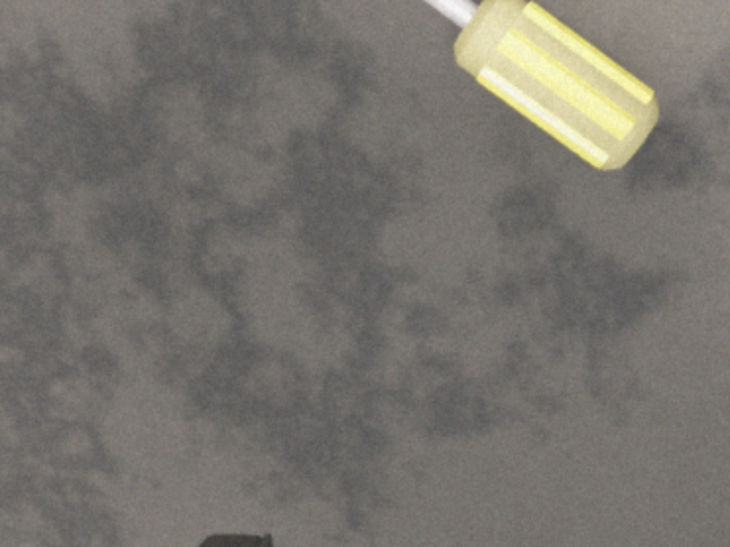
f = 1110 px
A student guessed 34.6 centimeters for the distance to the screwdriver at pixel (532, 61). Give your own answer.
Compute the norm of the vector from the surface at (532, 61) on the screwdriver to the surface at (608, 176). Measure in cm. 5 centimeters
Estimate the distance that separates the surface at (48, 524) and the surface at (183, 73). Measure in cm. 20.4 centimeters
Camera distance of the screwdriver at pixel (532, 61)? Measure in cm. 28.4 centimeters
